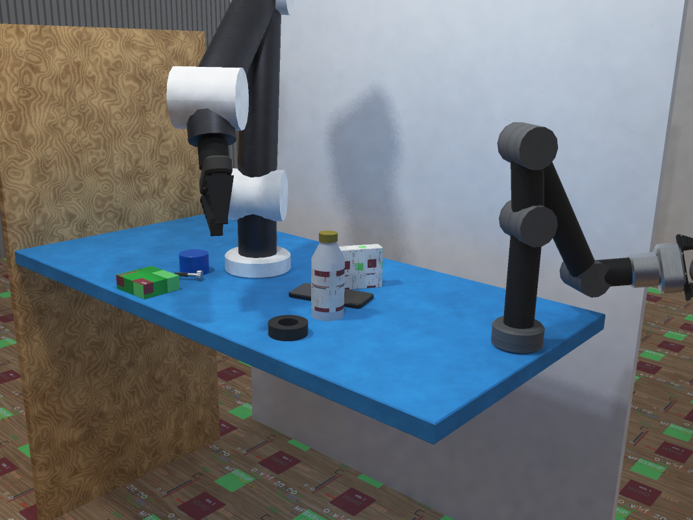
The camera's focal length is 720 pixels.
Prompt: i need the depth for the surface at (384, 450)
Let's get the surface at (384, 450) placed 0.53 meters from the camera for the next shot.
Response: 1.86 meters

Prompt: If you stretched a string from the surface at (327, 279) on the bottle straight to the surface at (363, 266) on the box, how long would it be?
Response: 0.18 meters

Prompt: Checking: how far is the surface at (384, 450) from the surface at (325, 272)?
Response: 0.87 meters

